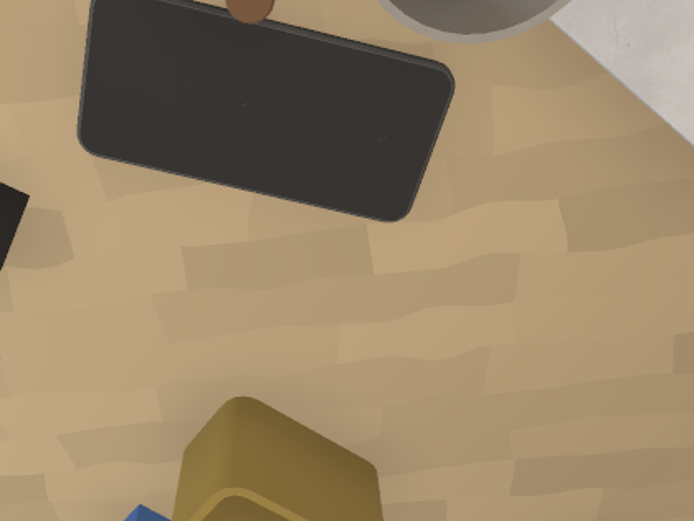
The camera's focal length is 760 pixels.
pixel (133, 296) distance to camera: 39 centimetres
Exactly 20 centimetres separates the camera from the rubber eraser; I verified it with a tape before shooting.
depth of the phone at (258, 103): 34 centimetres
